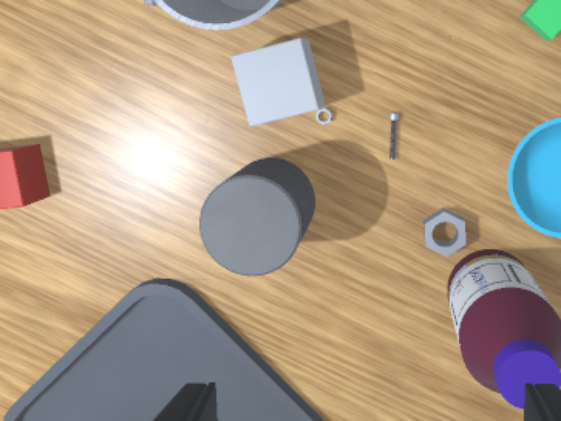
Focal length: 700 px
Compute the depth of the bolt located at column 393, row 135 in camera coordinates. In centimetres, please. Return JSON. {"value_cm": 43.9}
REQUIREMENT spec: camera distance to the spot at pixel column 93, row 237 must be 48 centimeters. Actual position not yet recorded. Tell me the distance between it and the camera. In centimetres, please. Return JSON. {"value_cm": 48.9}
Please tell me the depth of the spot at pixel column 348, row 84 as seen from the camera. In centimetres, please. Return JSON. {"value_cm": 44.1}
